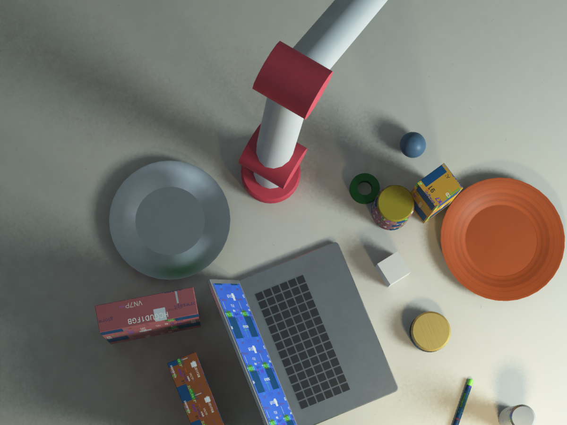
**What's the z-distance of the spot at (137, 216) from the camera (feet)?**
10.5

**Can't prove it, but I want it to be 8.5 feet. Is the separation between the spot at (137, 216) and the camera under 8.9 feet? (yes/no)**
no

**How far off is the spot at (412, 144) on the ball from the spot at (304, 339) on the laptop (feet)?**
1.6

